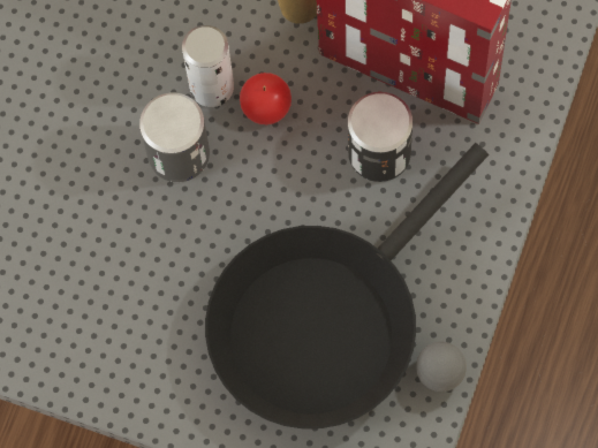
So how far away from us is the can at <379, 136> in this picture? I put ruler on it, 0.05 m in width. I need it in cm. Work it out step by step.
Actual span ≈ 5.0 cm (your figure)
Edge pixels: (348, 137), (410, 137)
Apparent span = 410 - 348 = 62 px
Focal length ≈ 2300 px
Depth = focal length · actual span / apparent span = 2300 · 5.0 / 62 = 185.5 cm
